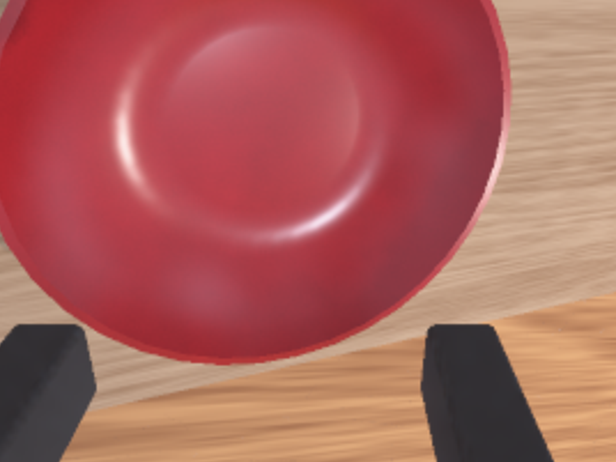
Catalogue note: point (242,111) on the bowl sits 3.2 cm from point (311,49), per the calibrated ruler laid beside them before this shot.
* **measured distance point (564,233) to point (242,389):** 17.3 cm
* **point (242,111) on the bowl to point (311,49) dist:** 3.2 cm
